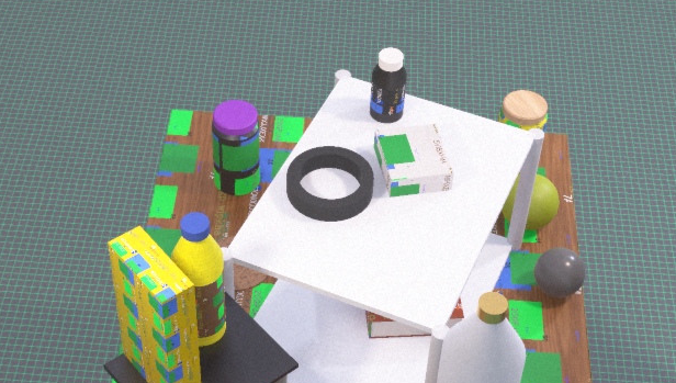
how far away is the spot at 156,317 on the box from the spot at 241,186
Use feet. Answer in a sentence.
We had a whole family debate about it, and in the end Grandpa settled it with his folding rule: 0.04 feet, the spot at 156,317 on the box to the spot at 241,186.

That 0.04 feet doesn't fit this picture. I'd estimate 1.8 feet.

